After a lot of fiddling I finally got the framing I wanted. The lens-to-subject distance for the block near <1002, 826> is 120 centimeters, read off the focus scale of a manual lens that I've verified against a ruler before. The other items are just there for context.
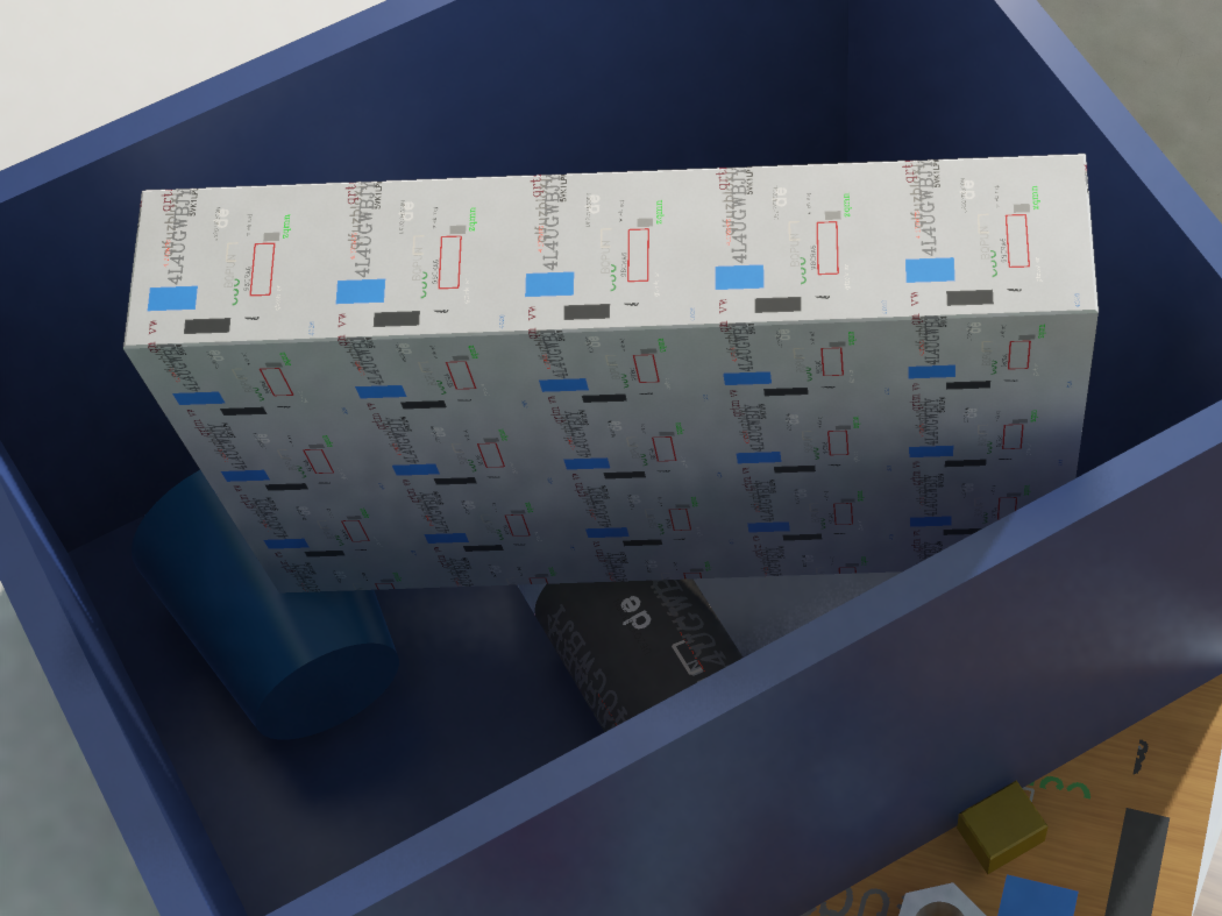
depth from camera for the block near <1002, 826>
120 centimeters
